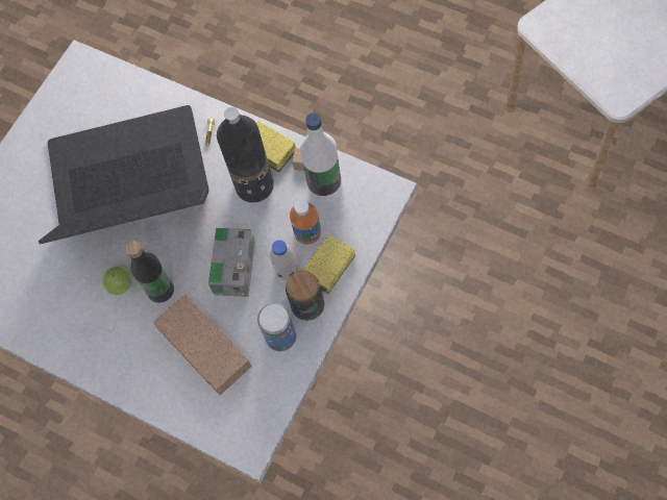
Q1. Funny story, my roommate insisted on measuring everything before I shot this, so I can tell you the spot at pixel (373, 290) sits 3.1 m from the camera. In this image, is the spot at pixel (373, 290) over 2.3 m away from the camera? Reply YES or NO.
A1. YES

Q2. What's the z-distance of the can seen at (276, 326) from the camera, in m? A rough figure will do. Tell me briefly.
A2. Depth: 2 m.

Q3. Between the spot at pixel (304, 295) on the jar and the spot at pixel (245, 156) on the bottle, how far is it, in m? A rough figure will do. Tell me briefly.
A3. Straight line: 0.3 m.

